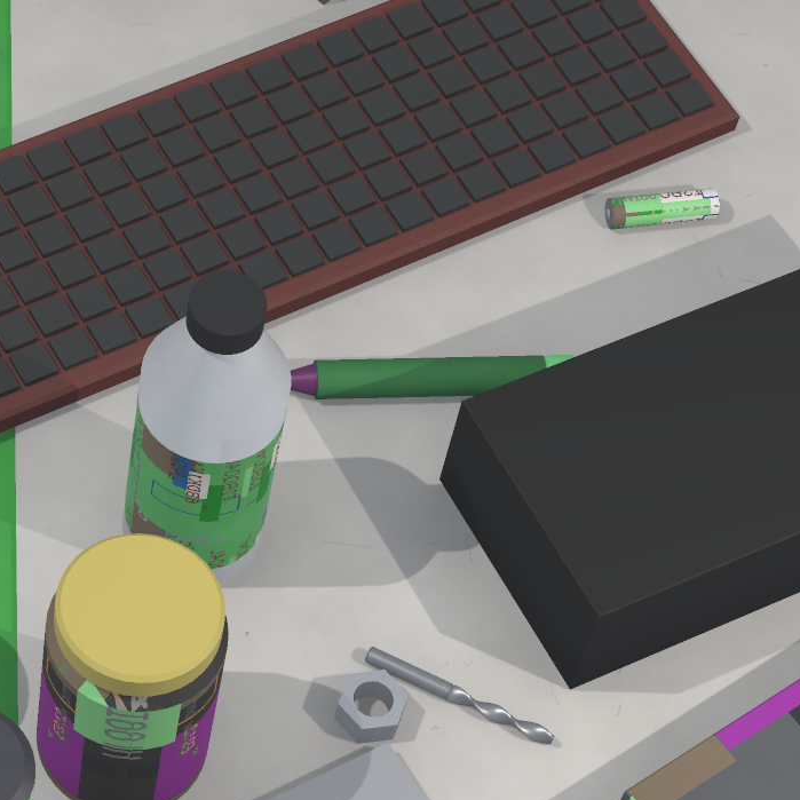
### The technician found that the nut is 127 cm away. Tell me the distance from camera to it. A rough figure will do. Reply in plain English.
Relative to the camera, the nut sits at a depth of 127 cm.

